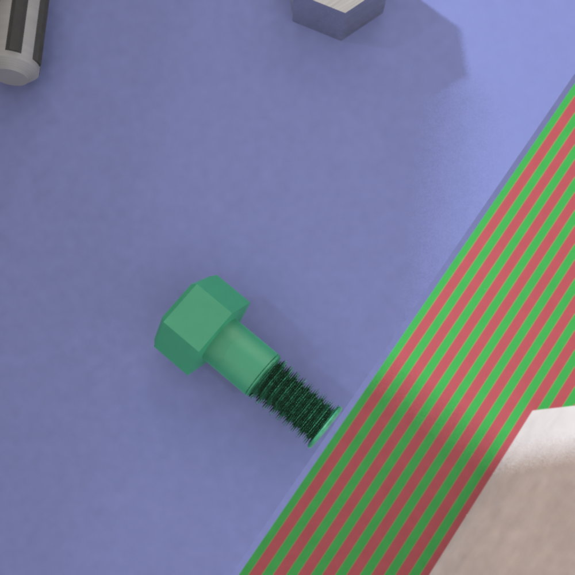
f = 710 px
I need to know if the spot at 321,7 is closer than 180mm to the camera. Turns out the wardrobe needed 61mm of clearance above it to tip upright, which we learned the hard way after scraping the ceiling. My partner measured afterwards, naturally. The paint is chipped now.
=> no
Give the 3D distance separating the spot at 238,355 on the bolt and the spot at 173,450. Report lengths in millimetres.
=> 40mm
